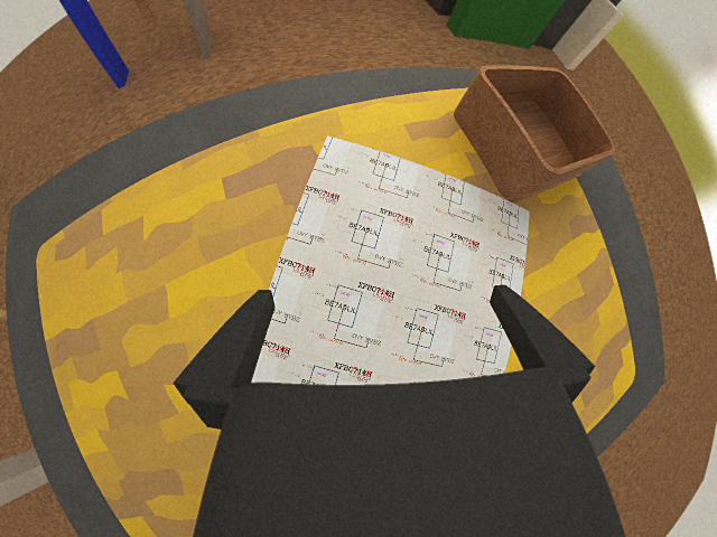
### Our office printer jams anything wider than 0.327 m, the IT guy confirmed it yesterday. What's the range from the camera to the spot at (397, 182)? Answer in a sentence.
The distance between the lens and the spot at (397, 182) is 0.238 m.

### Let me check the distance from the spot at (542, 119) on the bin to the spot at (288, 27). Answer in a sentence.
The vector from the spot at (542, 119) on the bin to the spot at (288, 27) has a length of 1.714 m.

